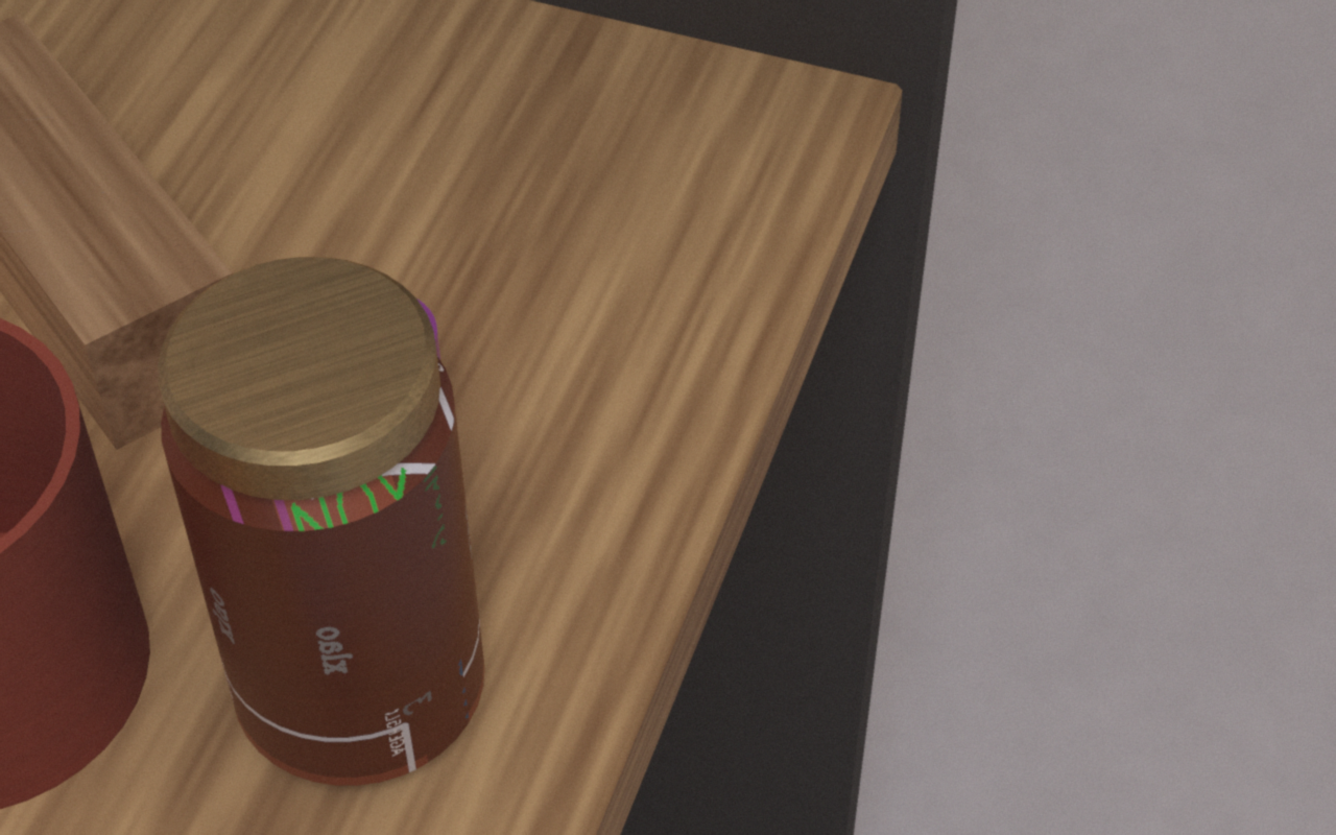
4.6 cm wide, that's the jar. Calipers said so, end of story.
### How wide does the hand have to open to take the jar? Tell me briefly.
The width of the jar is 4.6 cm.

